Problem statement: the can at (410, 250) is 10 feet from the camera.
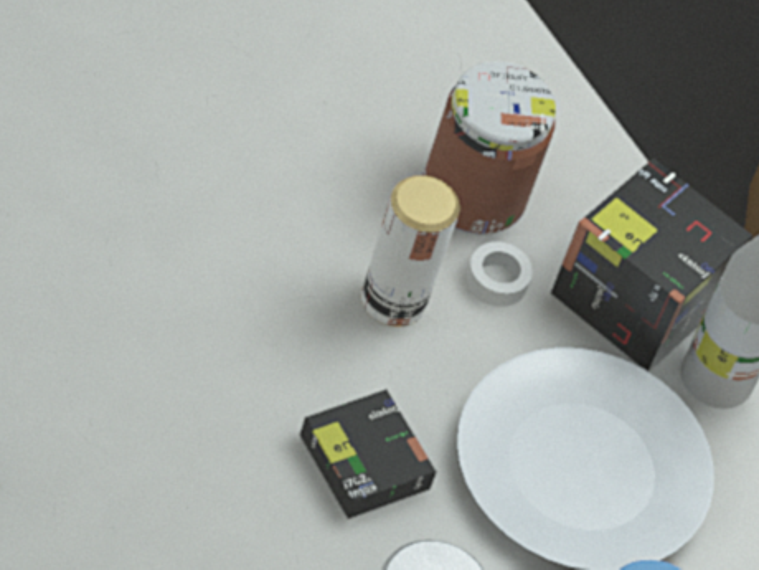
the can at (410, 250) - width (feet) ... 0.2
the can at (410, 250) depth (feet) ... 10
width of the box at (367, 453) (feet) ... 0.3
